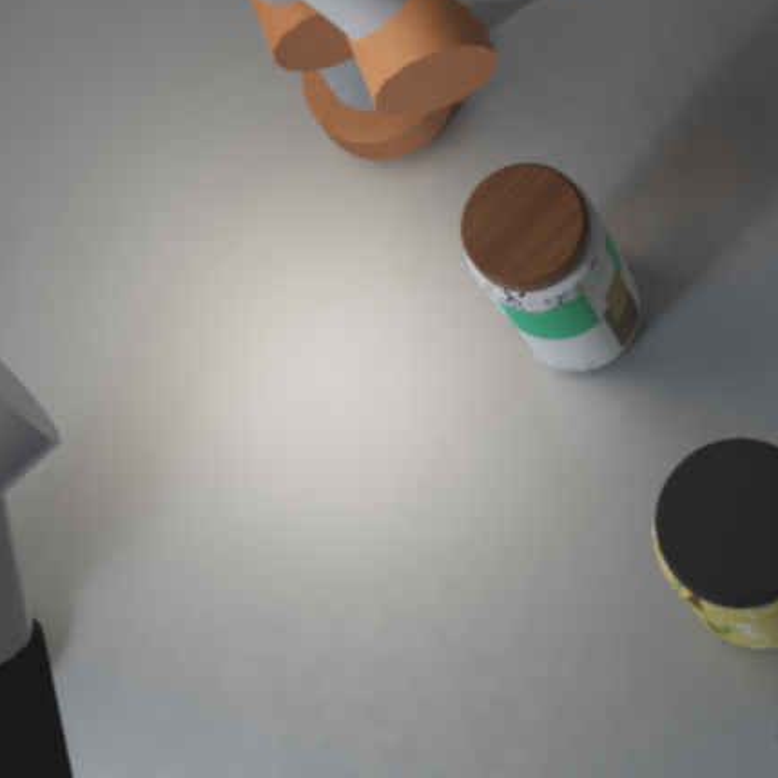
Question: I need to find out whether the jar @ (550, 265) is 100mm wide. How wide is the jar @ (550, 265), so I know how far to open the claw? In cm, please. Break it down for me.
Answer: Depth ≈ 110.9 cm
Edge pixels: (495, 304), (606, 230)
Apparent size = sqrt((606 - 495)^2 + (304 - 230)^2) = 133 px
Focal length ≈ 2390 px
Real size = depth * apparent size / focal length = 110.9 * 133 / 2390 = 6.2 cm
